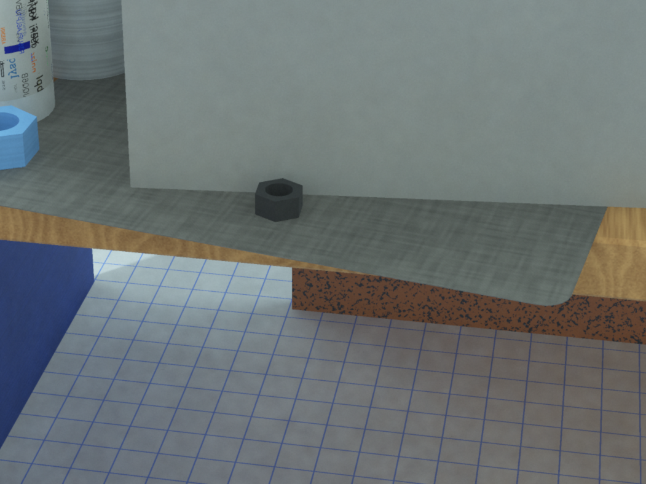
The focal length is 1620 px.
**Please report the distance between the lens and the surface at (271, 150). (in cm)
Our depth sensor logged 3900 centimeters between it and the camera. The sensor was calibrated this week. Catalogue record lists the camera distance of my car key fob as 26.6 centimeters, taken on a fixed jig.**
That 3900 centimeters doesn't fit this picture. I'd estimate 70.9 centimeters.

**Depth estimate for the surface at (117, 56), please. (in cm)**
approximately 82.4 centimeters

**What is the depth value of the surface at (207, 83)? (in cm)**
approximately 69.5 centimeters

